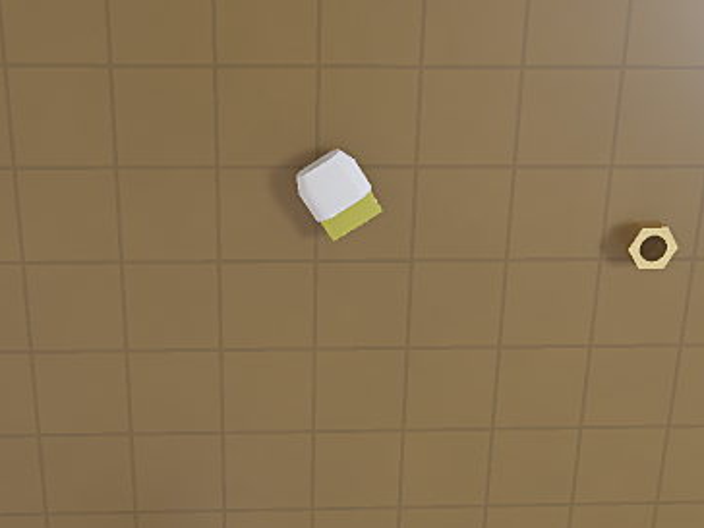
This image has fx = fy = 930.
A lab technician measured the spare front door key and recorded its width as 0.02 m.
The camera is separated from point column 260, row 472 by 0.38 m.
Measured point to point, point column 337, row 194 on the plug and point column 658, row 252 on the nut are 0.13 m apart.
